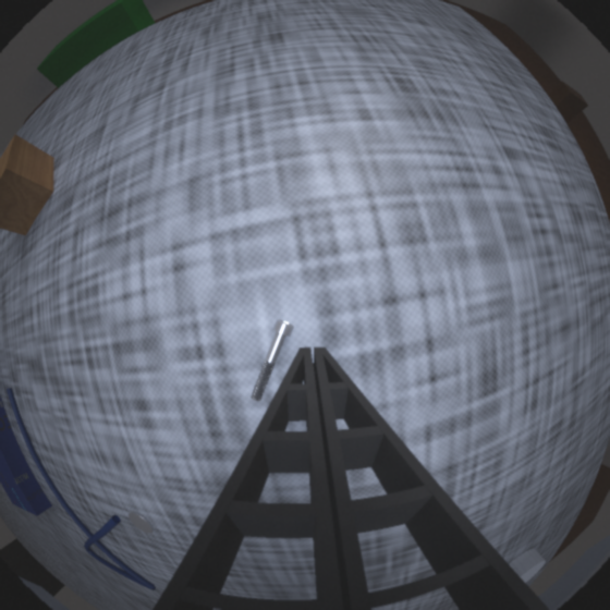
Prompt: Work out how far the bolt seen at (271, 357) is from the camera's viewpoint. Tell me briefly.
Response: Roughly 7.9cm.

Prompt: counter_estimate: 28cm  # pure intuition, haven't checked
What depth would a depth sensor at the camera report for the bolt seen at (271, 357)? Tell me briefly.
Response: 7.9cm or so.

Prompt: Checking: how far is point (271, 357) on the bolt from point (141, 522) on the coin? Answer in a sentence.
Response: My estimate is 14.2cm.

